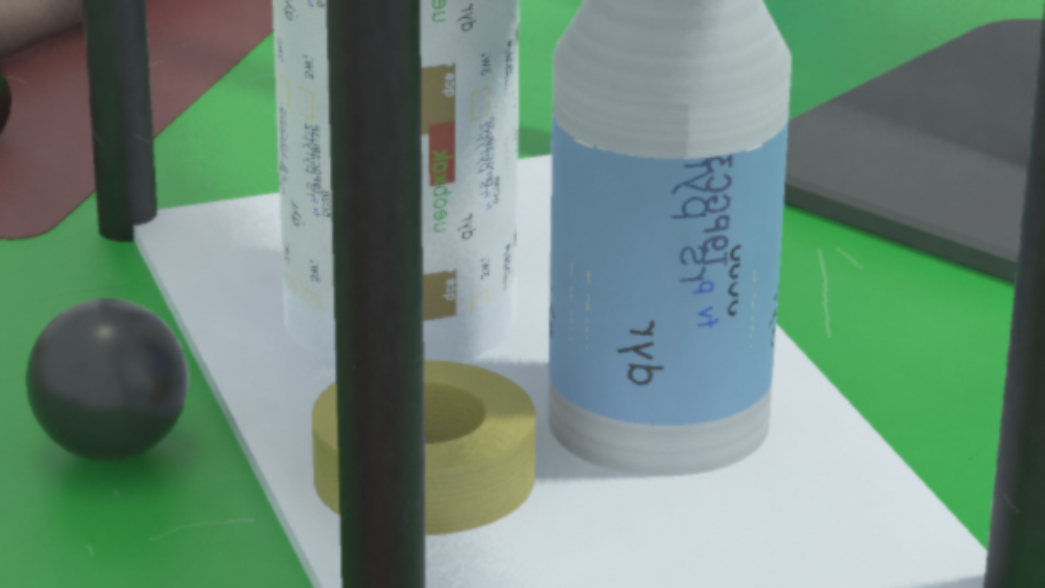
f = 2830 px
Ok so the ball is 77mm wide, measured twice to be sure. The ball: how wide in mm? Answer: 77mm
